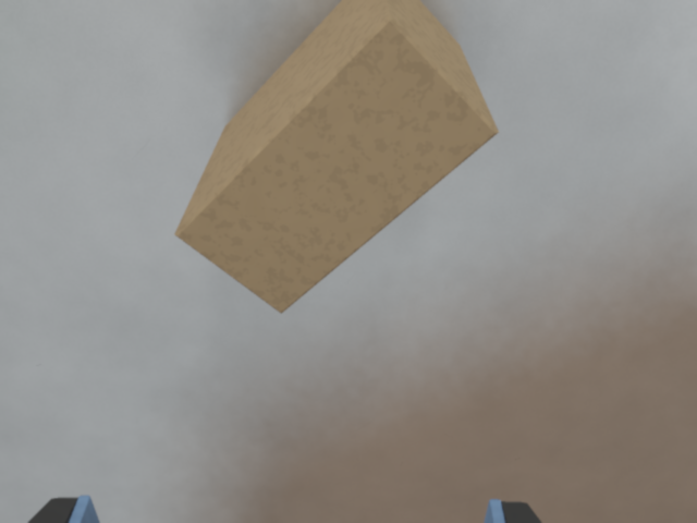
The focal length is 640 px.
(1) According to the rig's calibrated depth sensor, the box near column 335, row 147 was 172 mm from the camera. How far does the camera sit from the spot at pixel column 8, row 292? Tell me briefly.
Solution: 310 mm.
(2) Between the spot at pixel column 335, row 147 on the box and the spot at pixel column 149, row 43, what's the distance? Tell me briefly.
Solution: 113 mm
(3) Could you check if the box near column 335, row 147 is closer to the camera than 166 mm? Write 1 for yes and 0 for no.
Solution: 0
